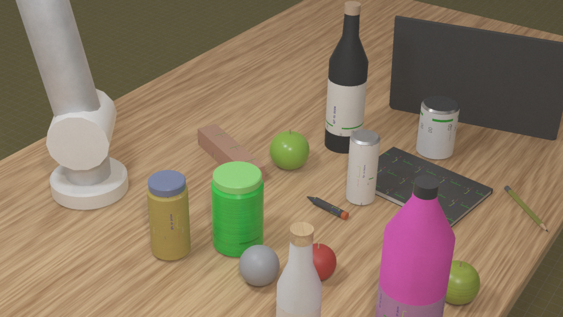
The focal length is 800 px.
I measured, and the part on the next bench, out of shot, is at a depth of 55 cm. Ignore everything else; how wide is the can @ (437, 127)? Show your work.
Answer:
Distance from the camera: about 157.3 cm
Endpoints: (419, 125), (456, 130)
Size in pixels = sqrt((456 - 419)^2 + (130 - 125)^2) = 37 px
Physical size = distance from the camera * size in pixels / focal length = 157.3 * 37 / 800 = 7.3 cm
